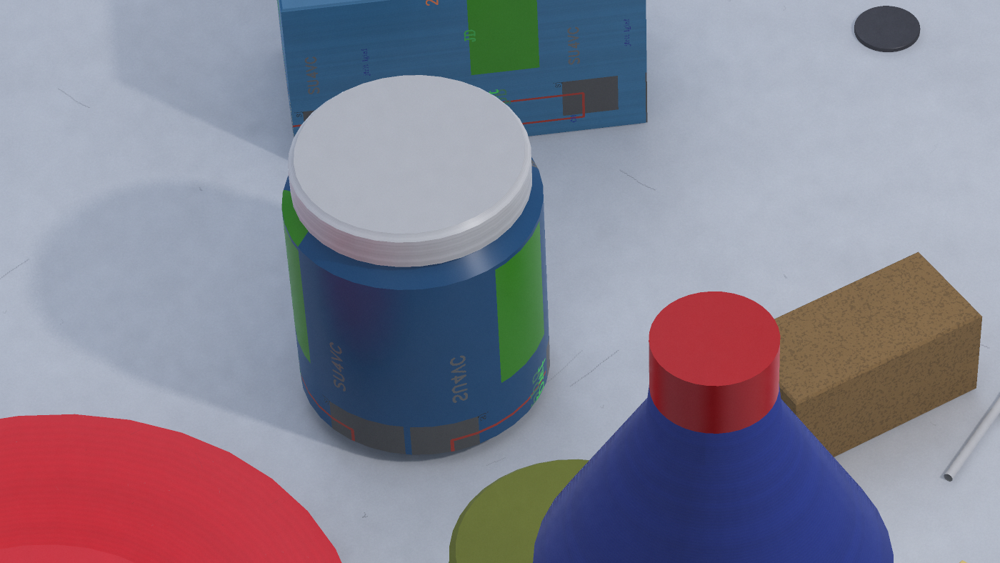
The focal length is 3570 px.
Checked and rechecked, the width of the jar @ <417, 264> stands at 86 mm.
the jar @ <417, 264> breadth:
86 mm
